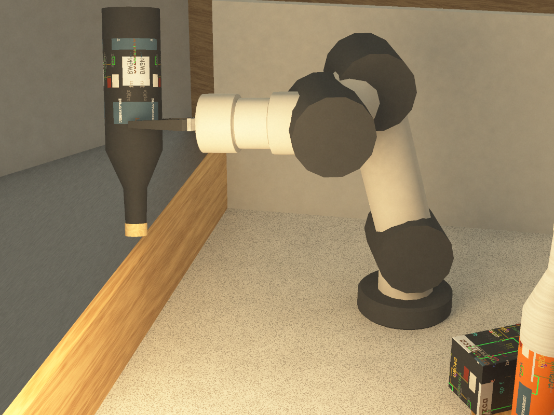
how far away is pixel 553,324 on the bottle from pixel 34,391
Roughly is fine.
Straight line: 56 centimeters.
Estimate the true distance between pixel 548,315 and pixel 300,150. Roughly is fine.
approx 36 centimeters
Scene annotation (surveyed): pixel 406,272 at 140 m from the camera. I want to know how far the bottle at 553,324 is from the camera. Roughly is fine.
I'd estimate 110 centimeters.
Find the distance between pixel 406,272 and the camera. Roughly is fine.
About 144 centimeters, going by the photo. Is 140 m a typo?
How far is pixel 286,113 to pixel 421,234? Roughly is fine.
Around 27 centimeters.
